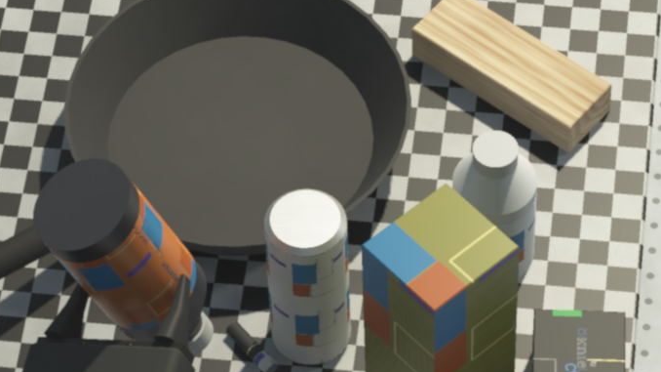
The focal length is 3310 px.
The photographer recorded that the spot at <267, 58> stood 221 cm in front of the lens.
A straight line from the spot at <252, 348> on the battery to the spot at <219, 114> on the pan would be 19 cm long.
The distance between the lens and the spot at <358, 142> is 217 cm.
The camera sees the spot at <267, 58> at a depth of 221 cm.
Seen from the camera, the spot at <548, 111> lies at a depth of 215 cm.
